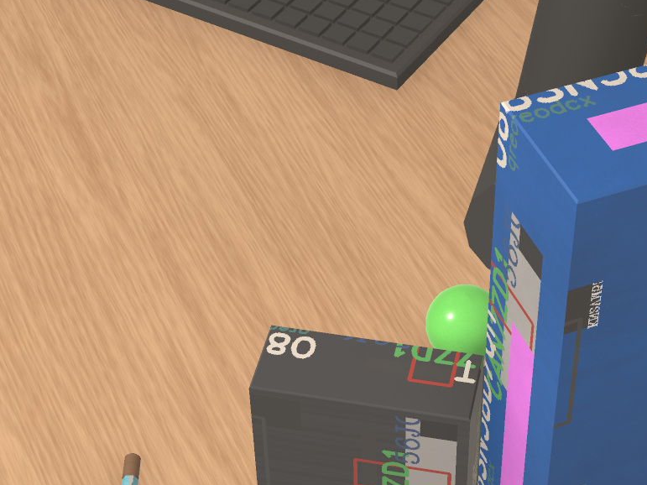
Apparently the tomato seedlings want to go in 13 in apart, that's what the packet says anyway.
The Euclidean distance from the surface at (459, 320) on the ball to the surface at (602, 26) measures 10.6 in.
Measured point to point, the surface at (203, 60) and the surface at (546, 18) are 19.3 in apart.
